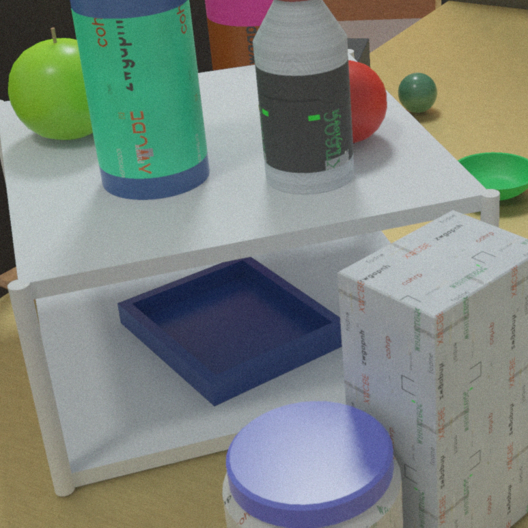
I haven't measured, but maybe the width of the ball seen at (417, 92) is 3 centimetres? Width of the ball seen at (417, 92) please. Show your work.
Depth ≈ 117.3 cm
Opposite edges: (397, 92), (436, 92)
Apparent size = 436 − 397 = 39 px
Focal length ≈ 1110 px
Actual size = depth × apparent size / focal length = 117.3 × 39 / 1110 = 4.1 cm
